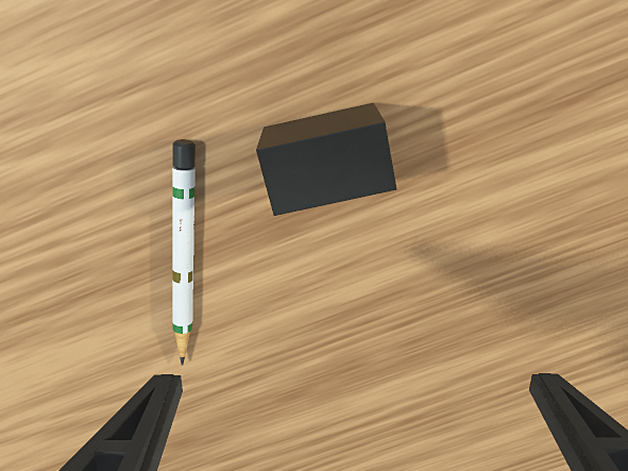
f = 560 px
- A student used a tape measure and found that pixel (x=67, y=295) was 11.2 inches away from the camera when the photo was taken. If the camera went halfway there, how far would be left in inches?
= 5.6
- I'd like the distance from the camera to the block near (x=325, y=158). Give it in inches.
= 8.5
